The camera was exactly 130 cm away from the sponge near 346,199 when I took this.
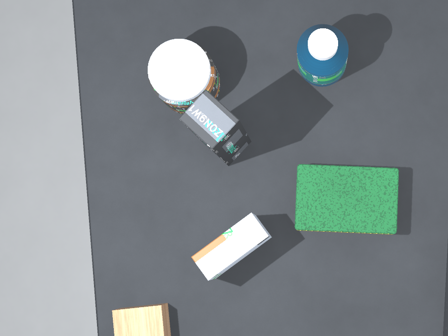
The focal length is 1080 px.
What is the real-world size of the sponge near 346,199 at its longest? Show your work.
Depth ≈ 130.0 cm, as given
Opposite edges: (295, 197), (397, 201)
Span in the image = √((397 - 295)² + (201 - 197)²) = 102 px
Actual span = depth · span in the image / focal length = 130.0 · 102 / 1080 = 12.3 cm
